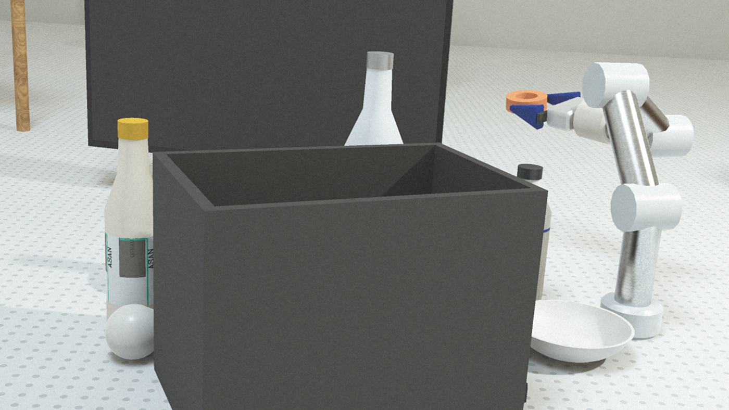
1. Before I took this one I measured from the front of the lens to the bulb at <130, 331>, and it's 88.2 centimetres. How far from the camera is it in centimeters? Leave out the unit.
88.2
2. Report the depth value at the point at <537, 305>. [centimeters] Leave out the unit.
103.9
